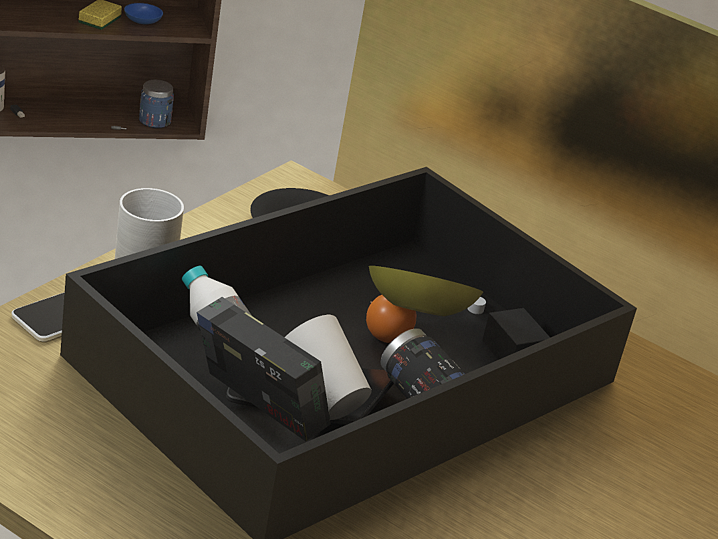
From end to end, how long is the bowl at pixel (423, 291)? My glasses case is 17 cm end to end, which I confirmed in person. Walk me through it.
Distance from the camera ≈ 192.0 cm
Edge pixels: (373, 282), (472, 304)
Apparent span = √((472 − 373)² + (304 − 282)²) = 101 px
Focal length ≈ 1530 px
Physical span = distance from the camera × apparent span ÷ focal length = 192.0 × 101 ÷ 1530 = 12.7 cm
